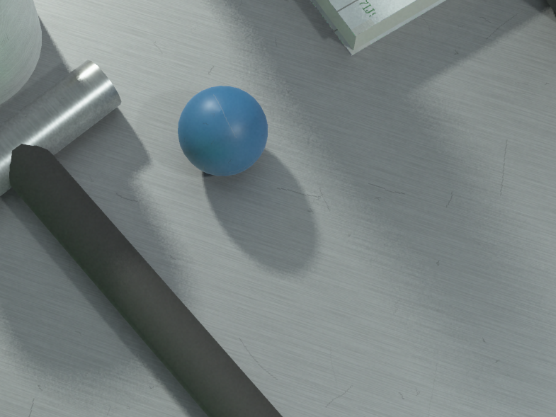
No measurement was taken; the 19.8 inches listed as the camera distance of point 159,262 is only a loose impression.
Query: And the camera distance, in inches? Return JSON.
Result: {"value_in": 23.8}
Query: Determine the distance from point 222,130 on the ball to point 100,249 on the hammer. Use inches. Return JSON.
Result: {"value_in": 3.1}
